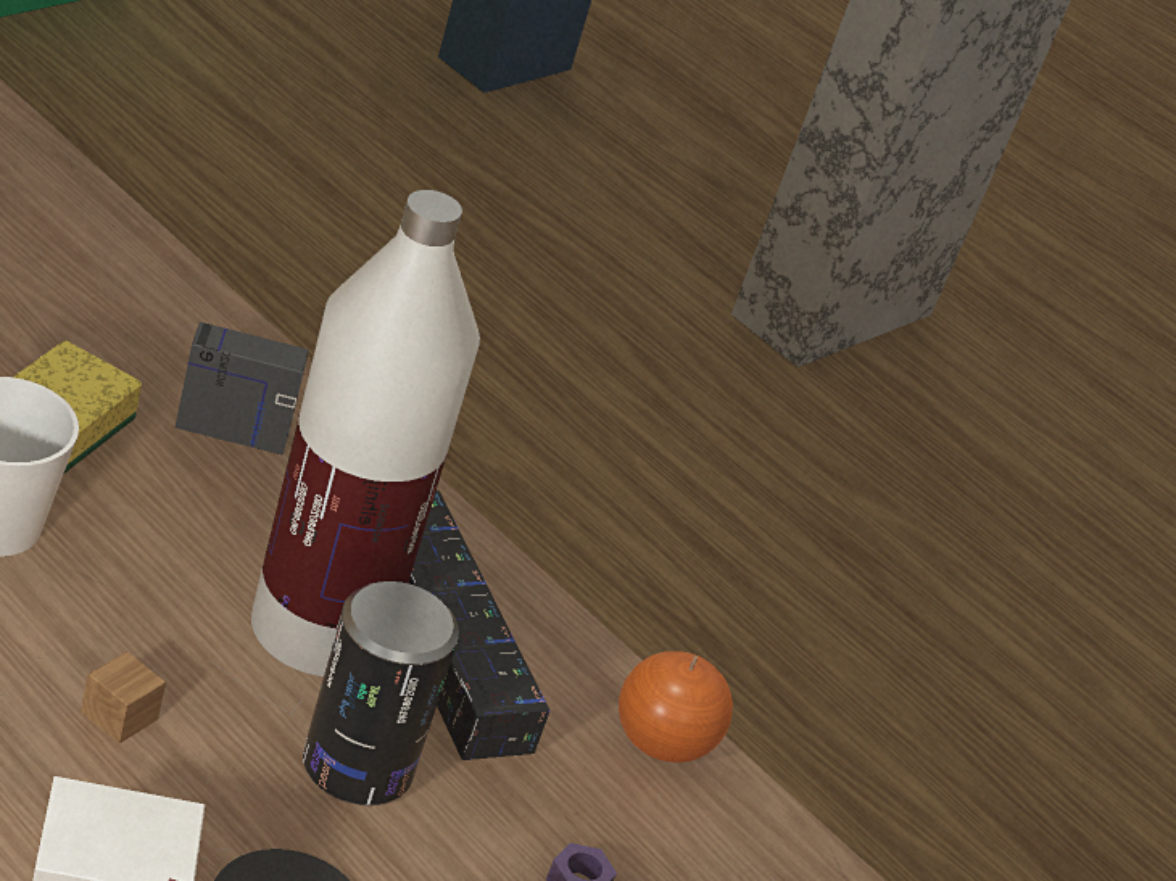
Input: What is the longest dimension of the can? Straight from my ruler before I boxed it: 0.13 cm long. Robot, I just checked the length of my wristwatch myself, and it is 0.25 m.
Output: 0.13 cm can't be right. It looks like about 0.13 m.
